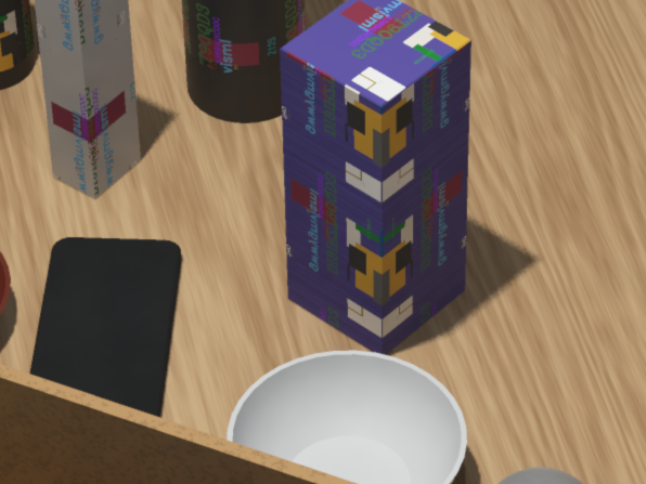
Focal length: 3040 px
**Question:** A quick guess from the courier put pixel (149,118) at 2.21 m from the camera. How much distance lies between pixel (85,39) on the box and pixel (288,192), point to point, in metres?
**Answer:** 0.15 m

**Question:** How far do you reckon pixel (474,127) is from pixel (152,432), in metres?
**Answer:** 0.42 m

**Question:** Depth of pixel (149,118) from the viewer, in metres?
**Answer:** 1.9 m

